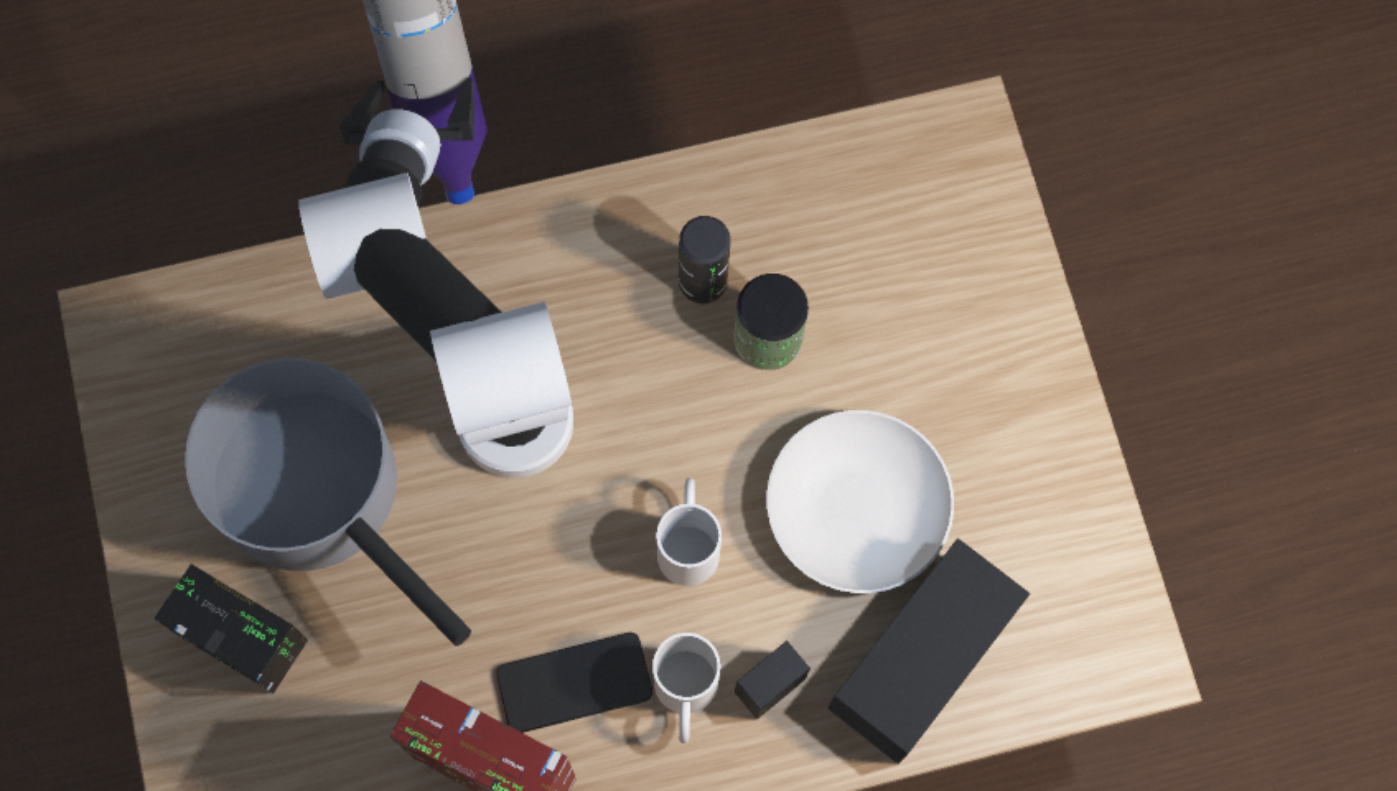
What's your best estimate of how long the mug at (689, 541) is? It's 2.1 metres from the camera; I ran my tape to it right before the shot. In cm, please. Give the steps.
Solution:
Distance ≈ 210.0 cm, as given
Edge pixels: (689, 478), (689, 585)
Size in the image = 585 - 478 = 107 px
Focal length ≈ 2030 px
True size = distance × size in the image / focal length = 210.0 × 107 / 2030 = 11.1 cm
